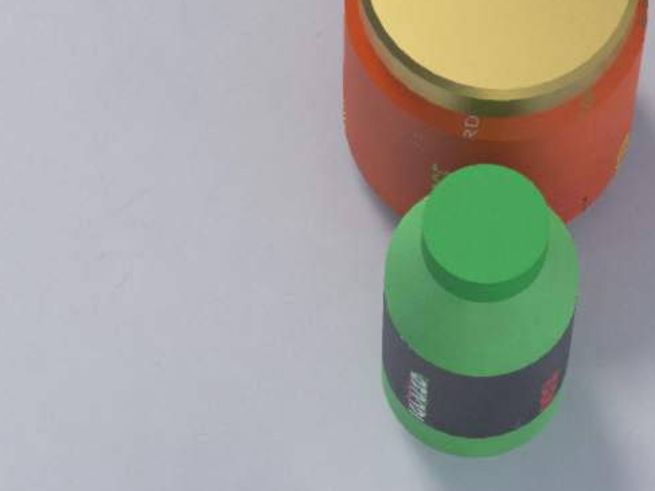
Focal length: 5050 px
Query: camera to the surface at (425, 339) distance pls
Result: 120.2cm.
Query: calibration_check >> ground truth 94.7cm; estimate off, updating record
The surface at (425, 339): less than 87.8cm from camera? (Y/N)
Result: N.
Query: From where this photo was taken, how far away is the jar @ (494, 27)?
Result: 95cm.
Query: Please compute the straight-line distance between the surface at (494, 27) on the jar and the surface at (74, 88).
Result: 11.3cm.
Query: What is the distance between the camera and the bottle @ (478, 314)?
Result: 93.8cm.
